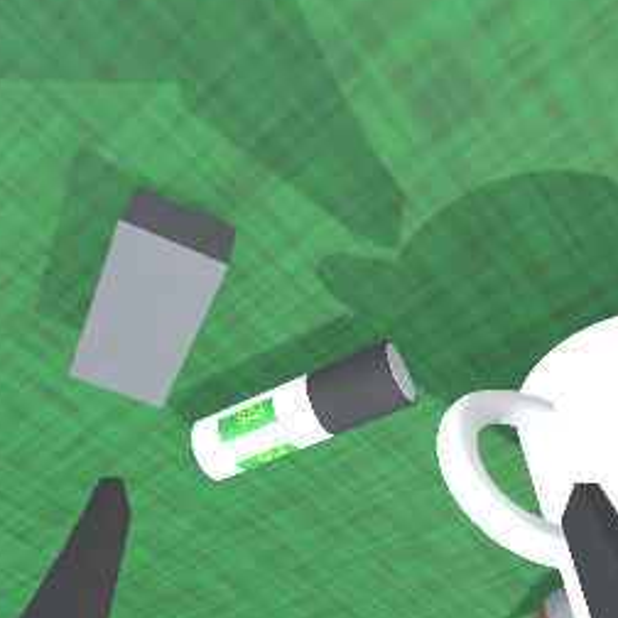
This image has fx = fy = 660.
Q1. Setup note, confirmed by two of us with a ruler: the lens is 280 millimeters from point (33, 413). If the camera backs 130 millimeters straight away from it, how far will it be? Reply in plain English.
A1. That comes to 410 millimeters.

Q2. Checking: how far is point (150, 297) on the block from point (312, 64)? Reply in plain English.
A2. 86 millimeters

